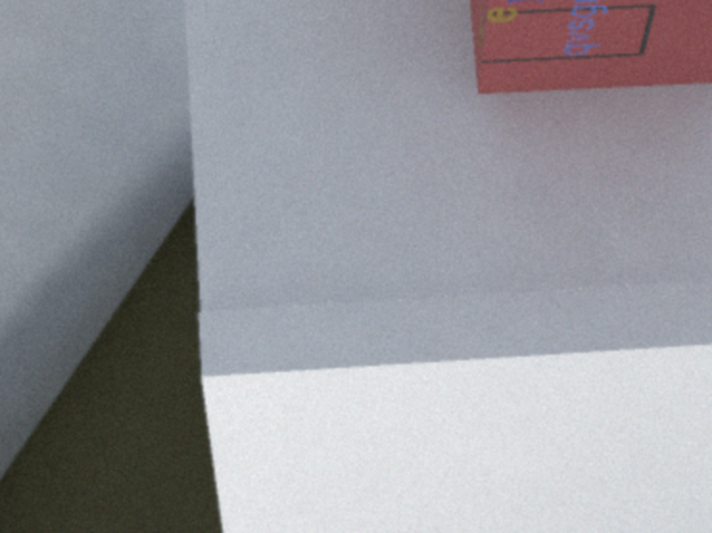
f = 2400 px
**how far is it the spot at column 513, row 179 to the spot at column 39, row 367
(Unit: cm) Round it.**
approximately 50 cm

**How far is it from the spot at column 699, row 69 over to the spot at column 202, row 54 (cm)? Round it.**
approximately 13 cm

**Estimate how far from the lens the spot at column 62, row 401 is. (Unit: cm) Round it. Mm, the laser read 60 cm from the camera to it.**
60 cm

